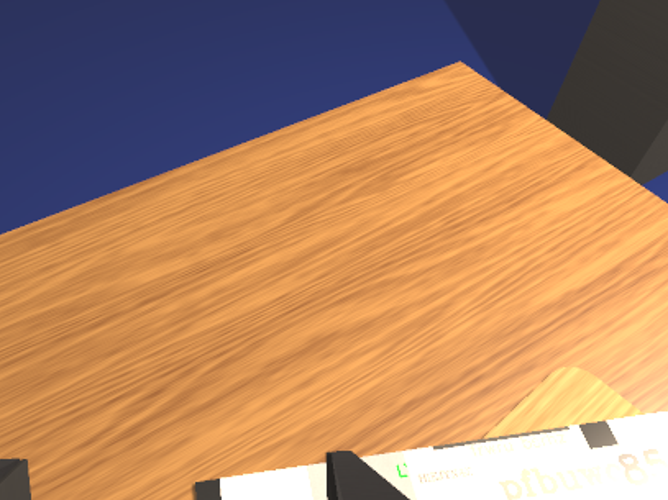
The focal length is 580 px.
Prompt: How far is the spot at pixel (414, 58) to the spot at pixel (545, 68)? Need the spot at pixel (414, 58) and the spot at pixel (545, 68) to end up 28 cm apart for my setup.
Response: 38 cm

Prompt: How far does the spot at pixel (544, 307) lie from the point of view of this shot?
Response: 30.2 cm

